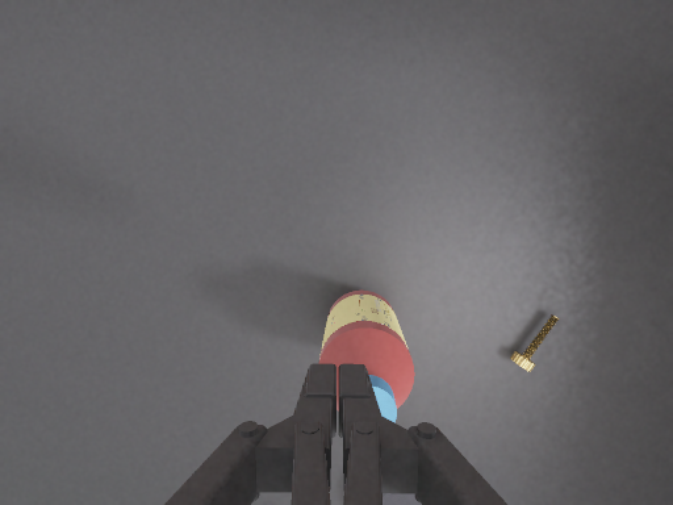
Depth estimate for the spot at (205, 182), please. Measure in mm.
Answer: 334
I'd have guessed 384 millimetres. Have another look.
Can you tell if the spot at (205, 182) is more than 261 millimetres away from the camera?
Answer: Yep.
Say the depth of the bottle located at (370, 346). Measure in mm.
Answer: 231
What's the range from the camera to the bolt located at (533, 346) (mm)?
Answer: 331
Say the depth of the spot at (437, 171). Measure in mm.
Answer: 324
